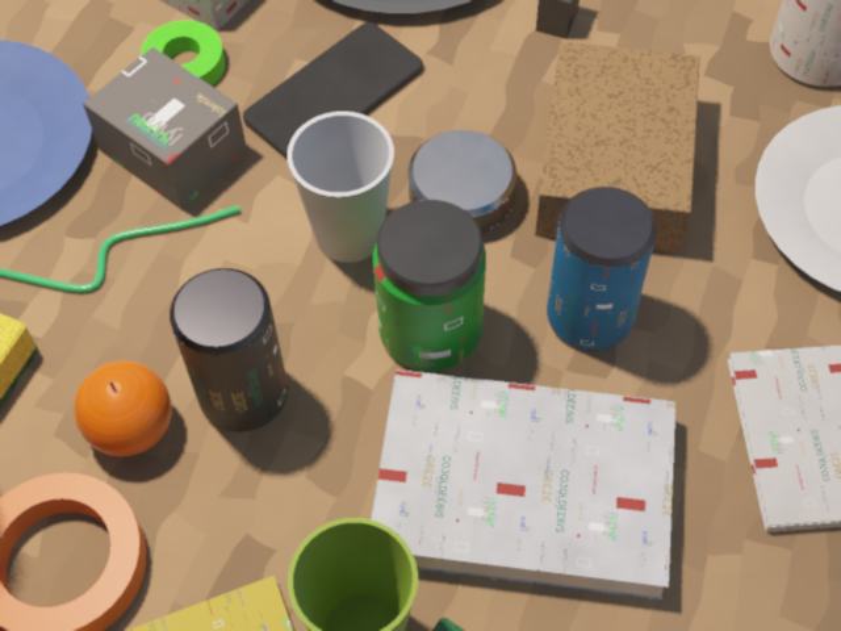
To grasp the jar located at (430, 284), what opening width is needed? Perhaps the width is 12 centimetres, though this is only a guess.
7.4 centimetres.
